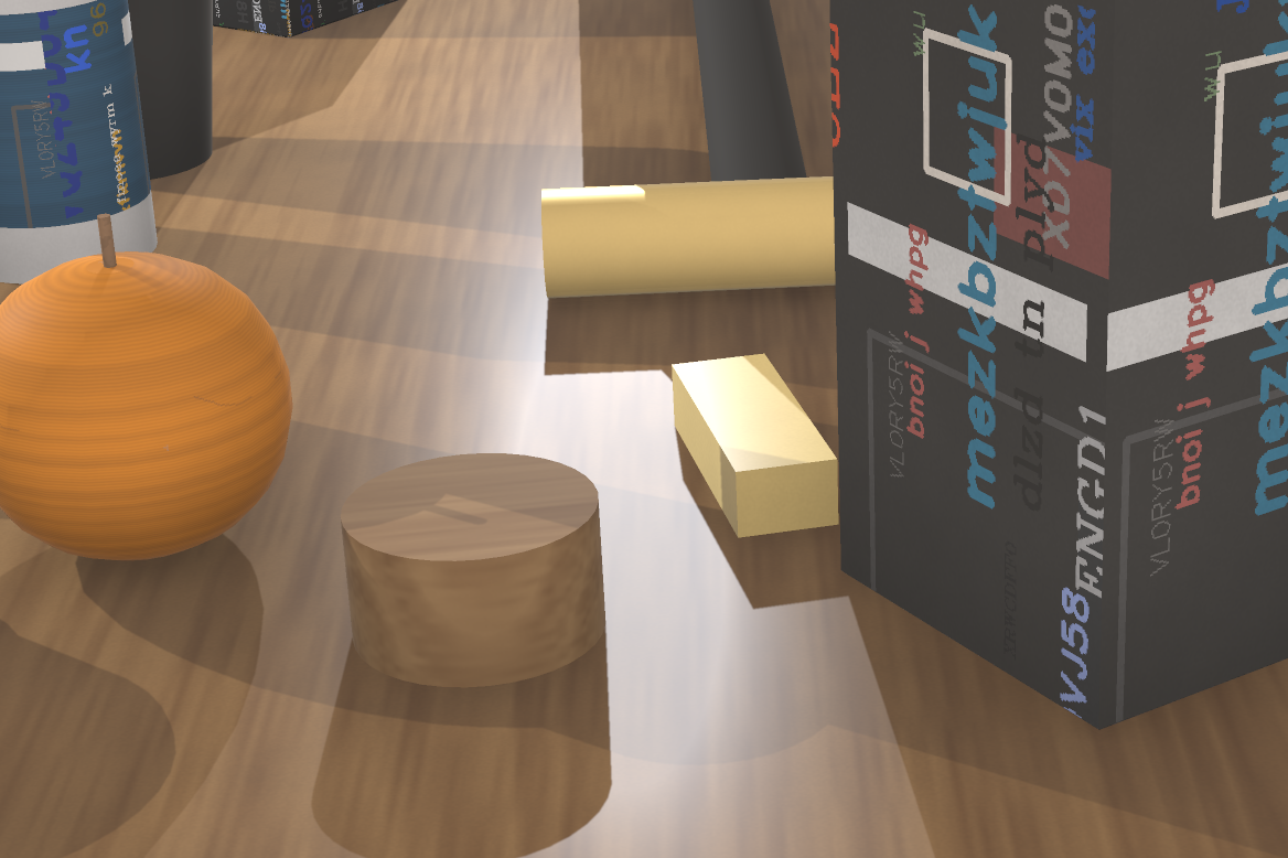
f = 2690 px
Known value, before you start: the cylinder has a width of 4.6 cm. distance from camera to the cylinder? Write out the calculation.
Physical size = 4.6 cm (as stated)
Endpoints: (346, 577), (601, 562)
Size in pixels = √((601 - 346)² + (577 - 562)²) = 255 px
Depth = focal length · physical size / size in pixels = 2690 · 4.6 / 255 = 48.5 cm
